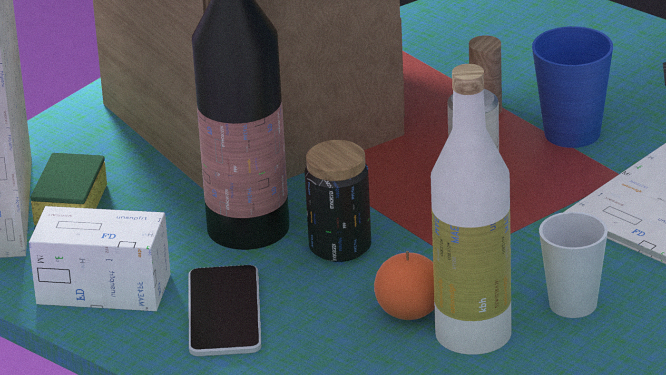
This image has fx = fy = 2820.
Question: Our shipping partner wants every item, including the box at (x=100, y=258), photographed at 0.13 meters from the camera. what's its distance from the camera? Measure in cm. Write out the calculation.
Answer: Actual span ≈ 14.4 cm
Endpoints: (30, 254), (169, 262)
Span in pixels = √((169 − 30)² + (262 − 254)²) = 139 px
Depth = focal length × actual span / span in pixels = 2820 × 14.4 / 139 = 292.1 cm
